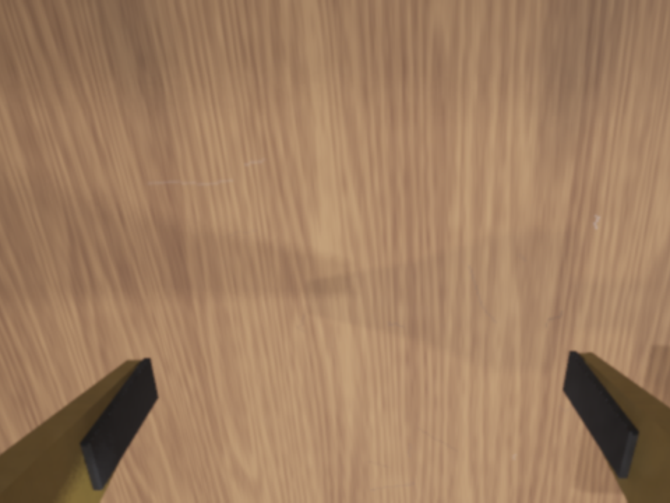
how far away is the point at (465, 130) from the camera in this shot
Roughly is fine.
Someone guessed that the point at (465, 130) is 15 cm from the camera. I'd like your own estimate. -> 12 cm
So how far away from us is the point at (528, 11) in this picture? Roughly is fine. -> 11 cm
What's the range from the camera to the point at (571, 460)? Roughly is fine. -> 16 cm
